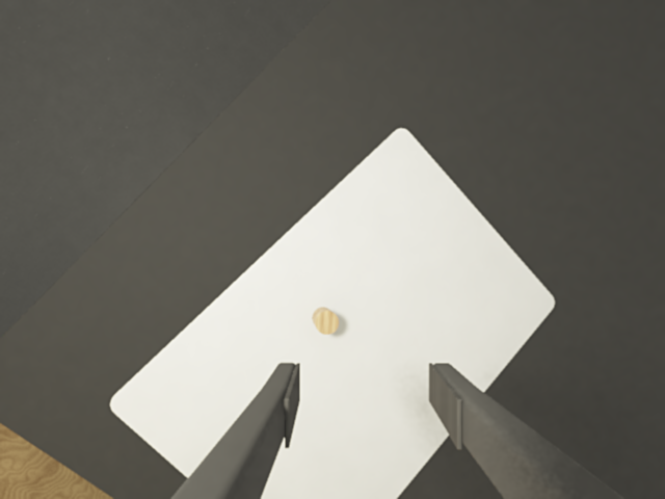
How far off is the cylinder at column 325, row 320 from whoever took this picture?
37.6 cm.

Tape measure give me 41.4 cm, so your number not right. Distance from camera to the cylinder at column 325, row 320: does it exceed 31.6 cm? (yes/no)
Yes.

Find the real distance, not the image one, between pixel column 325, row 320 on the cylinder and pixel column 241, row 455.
32.8 cm.

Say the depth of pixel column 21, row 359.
38.6 cm.

